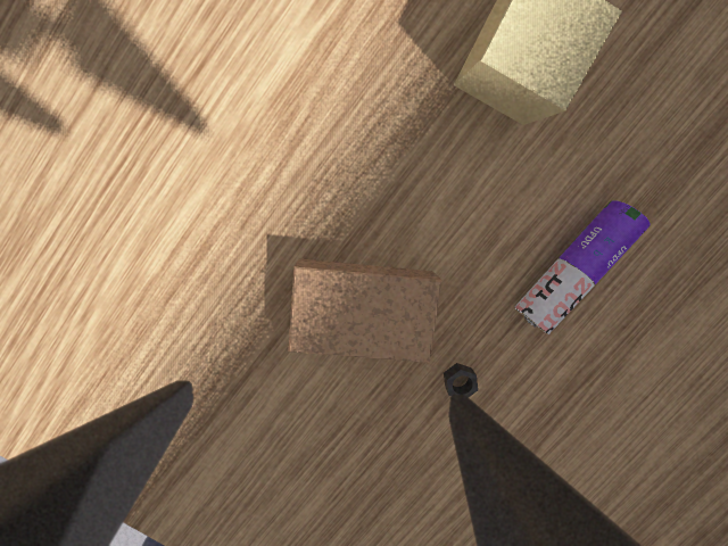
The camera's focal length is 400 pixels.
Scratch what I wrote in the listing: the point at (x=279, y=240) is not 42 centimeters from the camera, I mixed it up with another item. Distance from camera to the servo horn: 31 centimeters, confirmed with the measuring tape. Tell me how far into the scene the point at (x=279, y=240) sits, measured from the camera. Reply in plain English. The camera is separated from the point at (x=279, y=240) by 20 centimeters.
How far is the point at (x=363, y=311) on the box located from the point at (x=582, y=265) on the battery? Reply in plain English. The direct distance between the point at (x=363, y=311) on the box and the point at (x=582, y=265) on the battery works out to 11 centimeters.
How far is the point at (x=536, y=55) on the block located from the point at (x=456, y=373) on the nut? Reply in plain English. From the point at (x=536, y=55) on the block to the point at (x=456, y=373) on the nut it is 15 centimeters.
